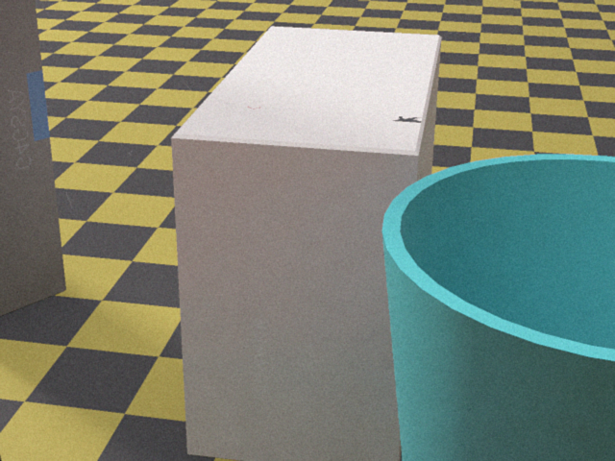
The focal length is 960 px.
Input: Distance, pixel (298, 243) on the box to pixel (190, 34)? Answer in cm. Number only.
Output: 48.4
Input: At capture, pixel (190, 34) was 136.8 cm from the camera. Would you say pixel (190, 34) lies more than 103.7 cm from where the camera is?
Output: yes
